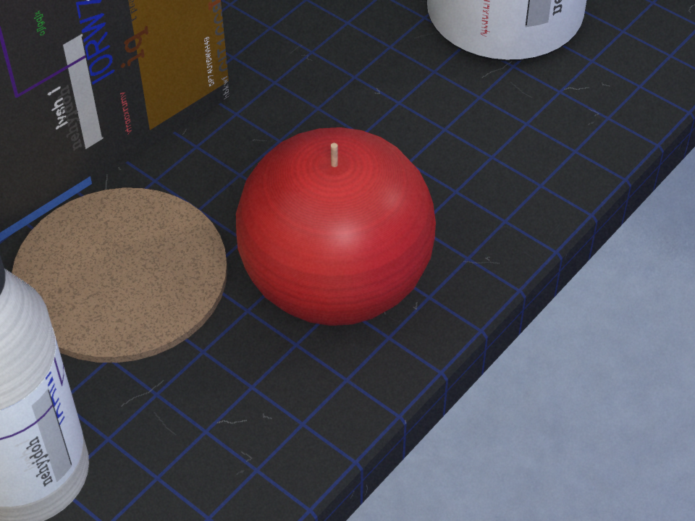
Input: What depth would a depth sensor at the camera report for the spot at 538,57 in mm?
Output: 663 millimeters.
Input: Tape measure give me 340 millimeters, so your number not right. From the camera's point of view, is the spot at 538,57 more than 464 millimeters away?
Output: No.
